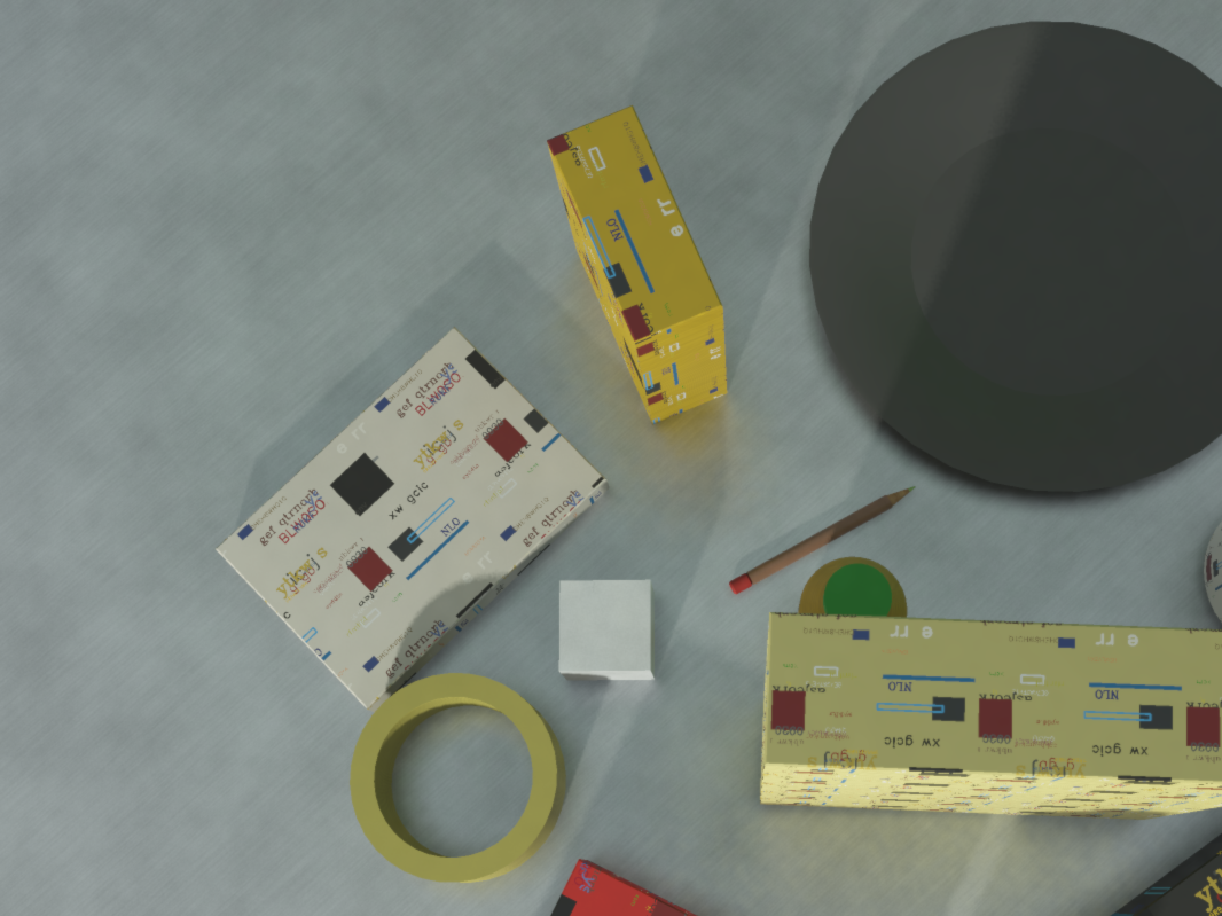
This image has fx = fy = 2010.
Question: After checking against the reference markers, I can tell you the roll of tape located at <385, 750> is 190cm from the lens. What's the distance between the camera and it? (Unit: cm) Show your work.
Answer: Distance from the camera ≈ 190.0 cm (your figure)
So the depth is 190.0 cm.
